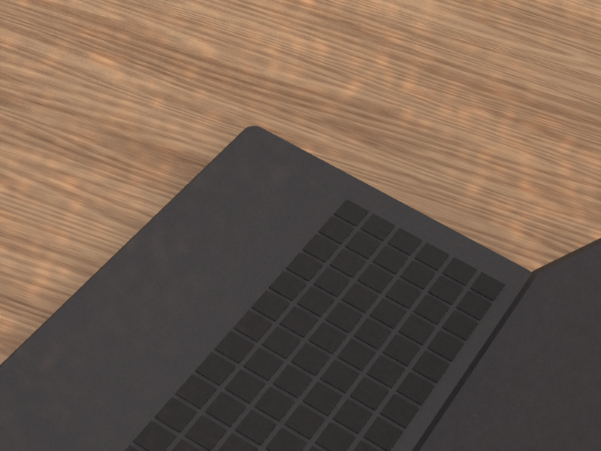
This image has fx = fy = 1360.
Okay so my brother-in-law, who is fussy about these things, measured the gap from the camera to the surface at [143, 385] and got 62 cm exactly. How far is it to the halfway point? 31 cm
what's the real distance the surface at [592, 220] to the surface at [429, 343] 15 cm
